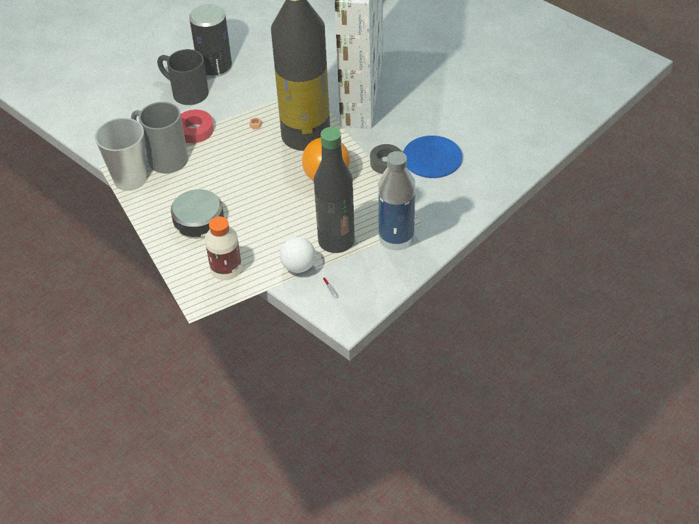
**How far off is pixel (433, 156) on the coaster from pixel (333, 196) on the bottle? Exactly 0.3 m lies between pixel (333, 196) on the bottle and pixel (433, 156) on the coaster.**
It's 0.3 m.

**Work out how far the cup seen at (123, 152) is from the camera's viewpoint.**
It's 1.84 m away.

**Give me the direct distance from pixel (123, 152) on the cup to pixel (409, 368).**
I get 1.07 m.

